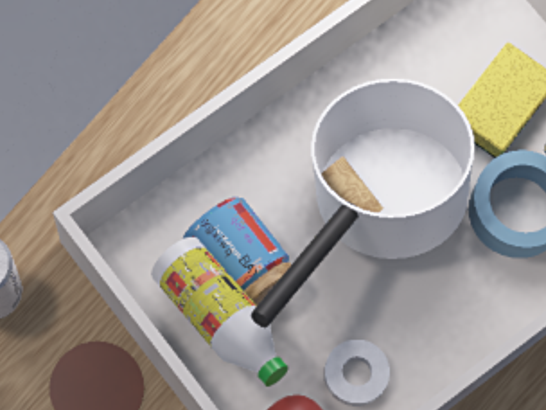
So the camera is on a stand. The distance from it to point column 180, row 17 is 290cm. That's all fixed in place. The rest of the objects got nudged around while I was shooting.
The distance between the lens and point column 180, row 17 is 290cm.
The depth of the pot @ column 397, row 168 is 211cm.
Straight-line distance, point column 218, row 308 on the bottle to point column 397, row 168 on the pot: 29cm.
